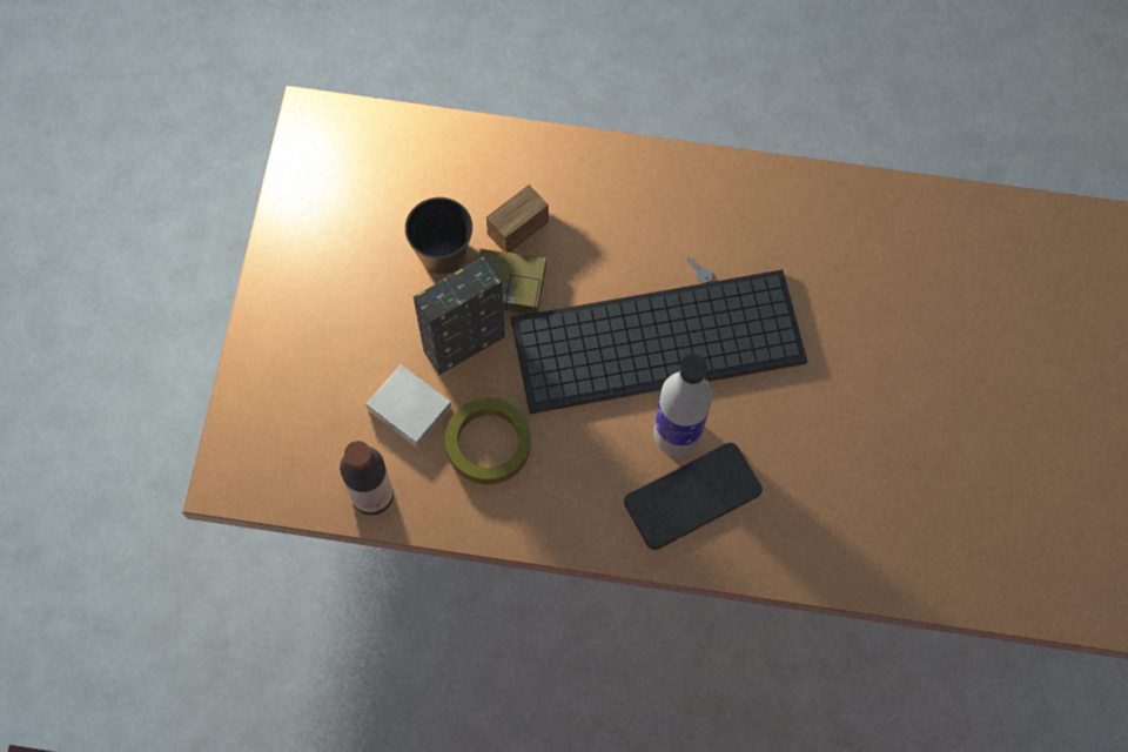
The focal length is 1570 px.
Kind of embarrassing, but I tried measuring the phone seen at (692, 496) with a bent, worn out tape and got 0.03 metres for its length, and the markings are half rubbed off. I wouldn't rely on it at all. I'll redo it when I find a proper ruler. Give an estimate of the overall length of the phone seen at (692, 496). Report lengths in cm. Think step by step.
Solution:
Depth ≈ 192.8 cm
Edge pixels: (636, 525), (749, 466)
Apparent span = √((749 - 636)² + (525 - 466)²) = 127 px
Real span = depth × apparent span / focal length = 192.8 × 127 / 1570 = 15.6 cm
